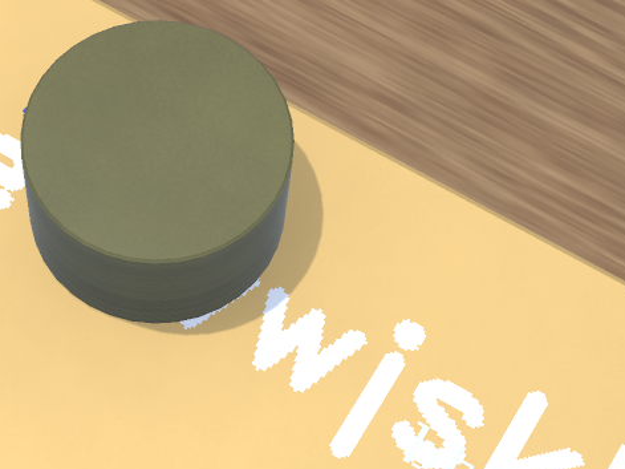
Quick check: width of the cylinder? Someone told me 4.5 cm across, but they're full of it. I'd say 5.6 cm.
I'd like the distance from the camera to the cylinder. The cylinder sits about 40.9 cm away.
